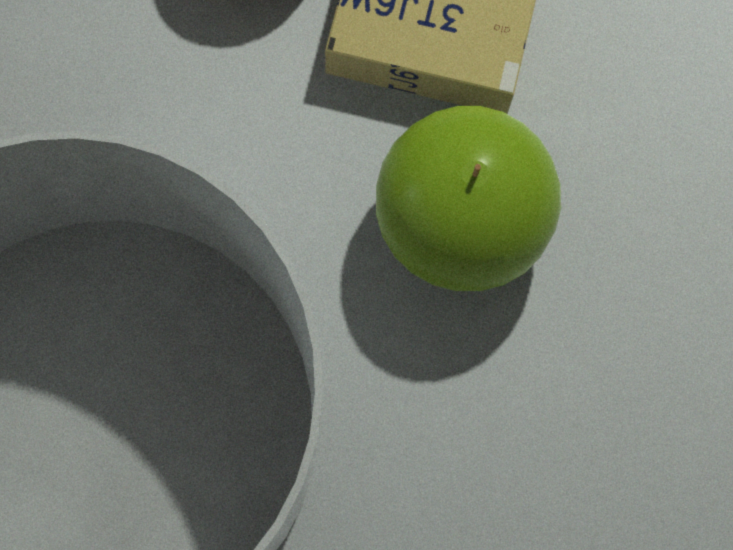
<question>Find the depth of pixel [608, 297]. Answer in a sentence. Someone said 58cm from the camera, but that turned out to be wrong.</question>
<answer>It's about 66.8cm away.</answer>
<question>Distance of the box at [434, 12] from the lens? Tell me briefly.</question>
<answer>Close to 66.7cm.</answer>
